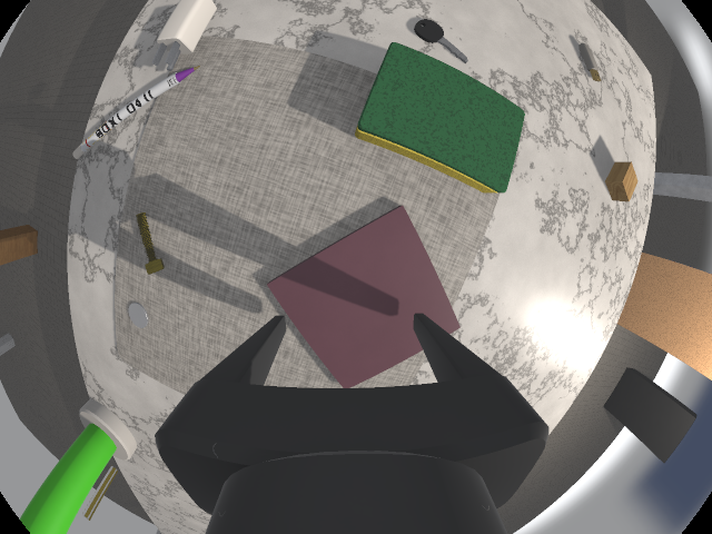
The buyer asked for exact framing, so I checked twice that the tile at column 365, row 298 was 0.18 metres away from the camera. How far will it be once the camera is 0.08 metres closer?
0.1 metres
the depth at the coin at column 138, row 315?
Roughly 0.17 metres
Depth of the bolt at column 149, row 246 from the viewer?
Roughly 0.16 metres
